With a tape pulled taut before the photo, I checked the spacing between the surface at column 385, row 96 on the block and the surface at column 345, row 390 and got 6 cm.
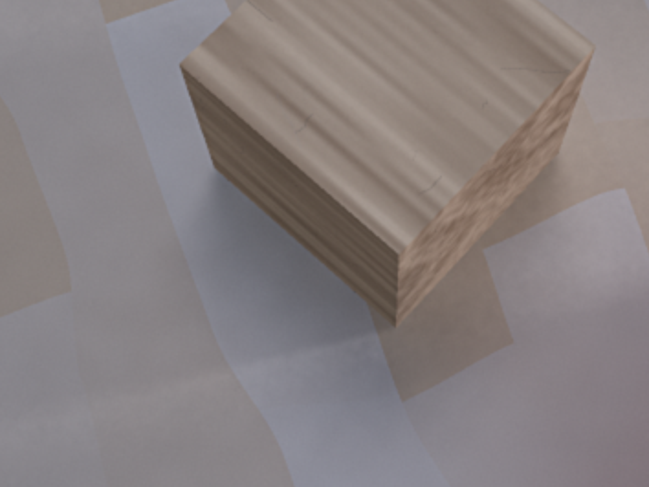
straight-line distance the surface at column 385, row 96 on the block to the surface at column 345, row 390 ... 6 cm
